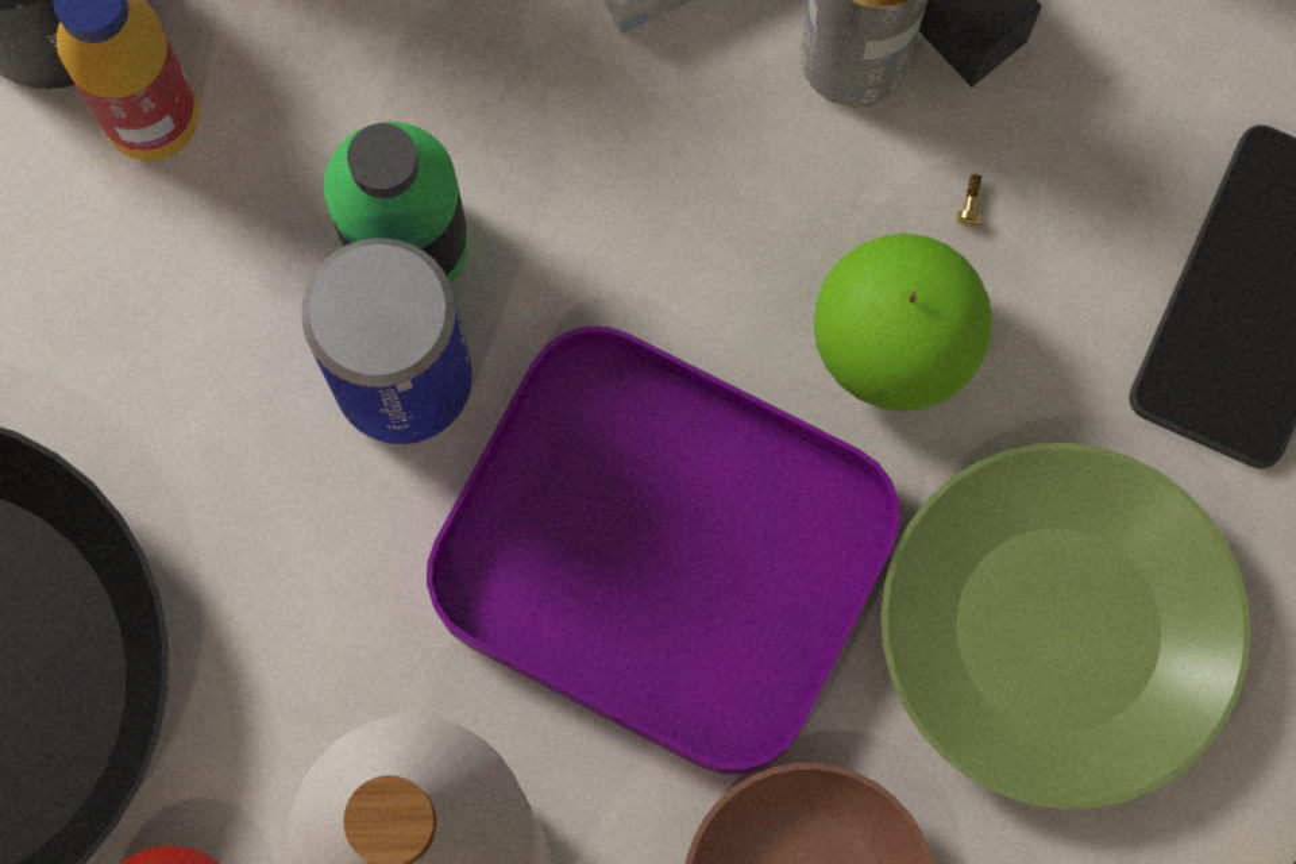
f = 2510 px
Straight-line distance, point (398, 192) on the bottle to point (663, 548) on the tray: 21 centimeters.
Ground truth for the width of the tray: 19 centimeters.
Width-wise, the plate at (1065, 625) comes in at 17 centimeters.
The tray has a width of 19 centimeters.
